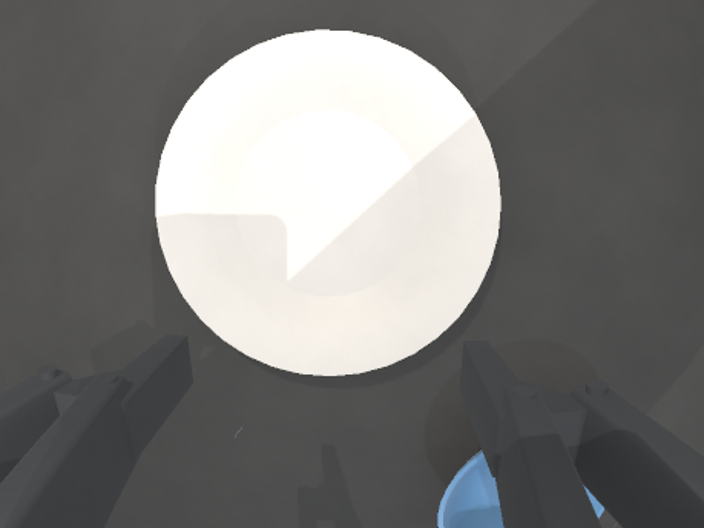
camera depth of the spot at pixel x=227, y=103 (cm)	21.5
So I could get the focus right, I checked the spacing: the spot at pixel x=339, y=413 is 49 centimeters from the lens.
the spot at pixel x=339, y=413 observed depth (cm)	49
